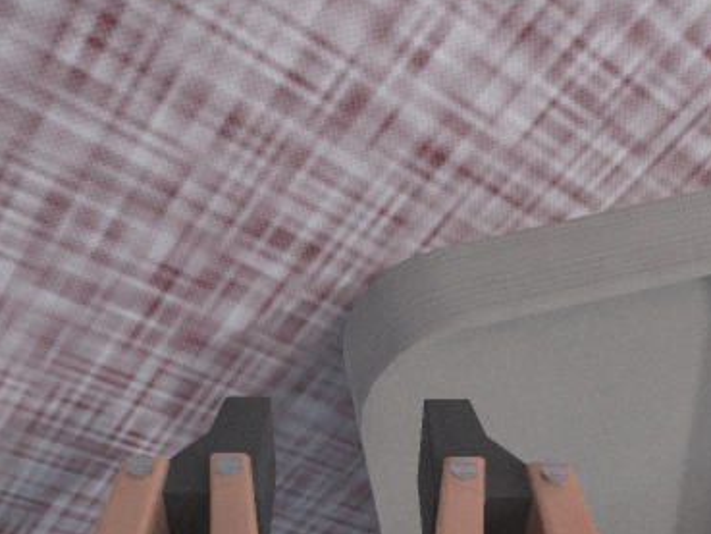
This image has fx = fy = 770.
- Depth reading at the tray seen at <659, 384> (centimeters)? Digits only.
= 21.6
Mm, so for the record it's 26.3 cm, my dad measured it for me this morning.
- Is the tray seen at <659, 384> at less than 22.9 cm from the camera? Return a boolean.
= False
